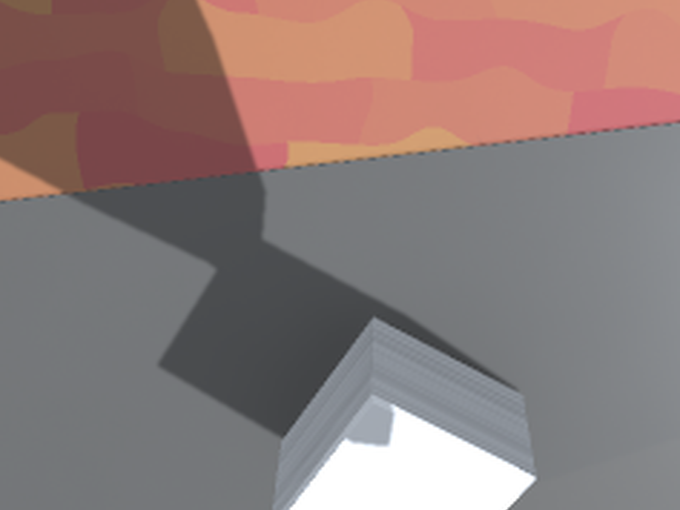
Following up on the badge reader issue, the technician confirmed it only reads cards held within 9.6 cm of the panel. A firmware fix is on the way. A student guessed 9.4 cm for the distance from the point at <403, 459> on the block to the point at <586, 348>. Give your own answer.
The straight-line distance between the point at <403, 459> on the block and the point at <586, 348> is 3.7 cm.
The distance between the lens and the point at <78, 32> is 15.9 cm.
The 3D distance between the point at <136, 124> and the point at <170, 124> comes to 0.5 cm.
